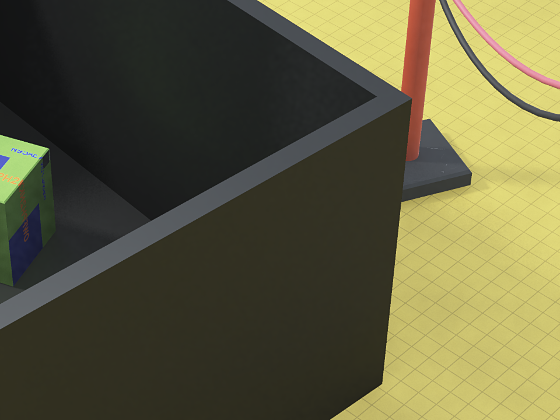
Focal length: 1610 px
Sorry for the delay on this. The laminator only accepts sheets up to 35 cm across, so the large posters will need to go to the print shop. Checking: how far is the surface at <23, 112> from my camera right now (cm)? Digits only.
117.8
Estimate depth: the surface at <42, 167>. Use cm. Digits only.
104.2
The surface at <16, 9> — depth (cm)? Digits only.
111.6
